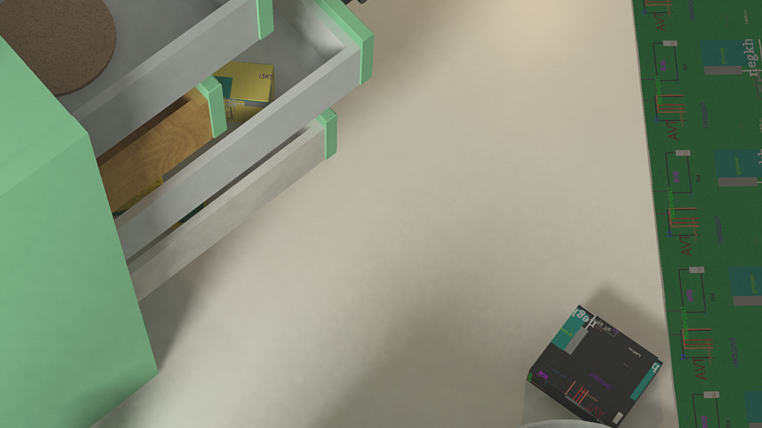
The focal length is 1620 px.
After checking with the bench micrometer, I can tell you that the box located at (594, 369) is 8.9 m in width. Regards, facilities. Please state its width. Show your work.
8.9 m can't be right, so I'll go by the picture.
Distance ≈ 141.5 cm
Edges: (551, 340), (637, 400)
Size in pixels = √((637 - 551)² + (400 - 340)²) = 105 px
Physical size = distance · size in pixels / focal length = 141.5 · 105 / 1620 = 9.2 cm
